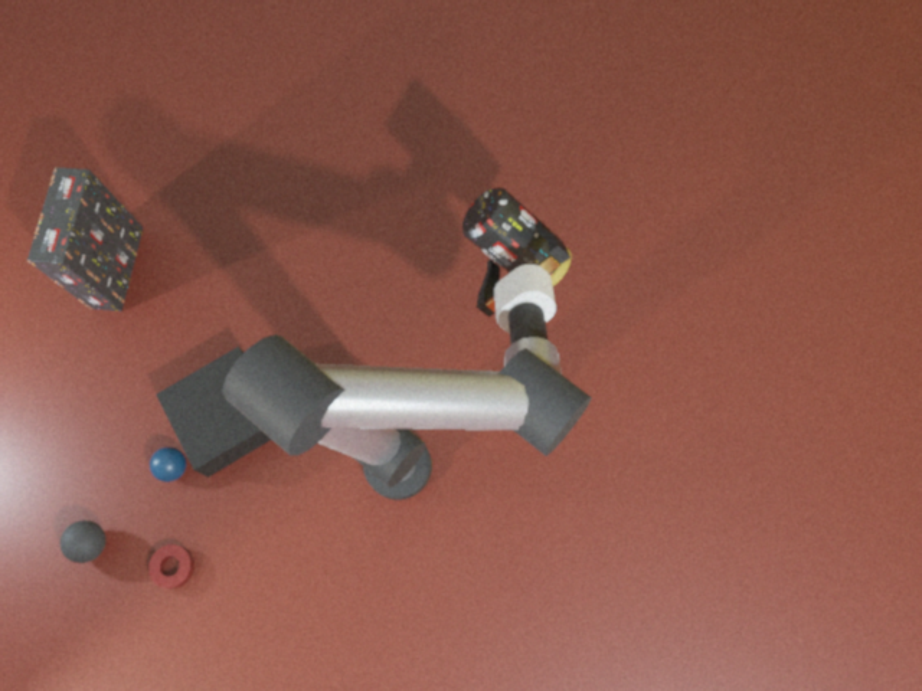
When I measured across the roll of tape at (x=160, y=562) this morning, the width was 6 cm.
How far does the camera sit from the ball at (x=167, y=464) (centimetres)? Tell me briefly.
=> Depth: 114 cm.
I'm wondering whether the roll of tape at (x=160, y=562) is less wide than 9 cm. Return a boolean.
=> True
